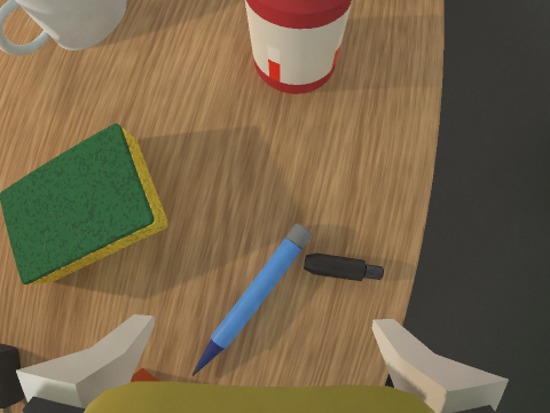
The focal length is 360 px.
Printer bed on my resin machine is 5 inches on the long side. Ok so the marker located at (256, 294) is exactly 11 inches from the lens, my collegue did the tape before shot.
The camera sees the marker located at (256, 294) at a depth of 11 inches.
